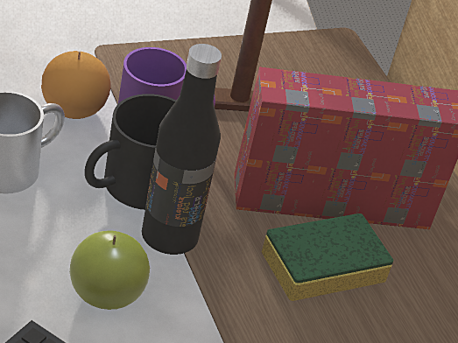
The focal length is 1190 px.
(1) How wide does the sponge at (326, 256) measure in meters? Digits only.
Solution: 0.079
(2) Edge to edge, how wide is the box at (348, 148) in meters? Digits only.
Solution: 0.152
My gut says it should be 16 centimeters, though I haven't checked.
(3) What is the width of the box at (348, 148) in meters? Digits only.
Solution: 0.152
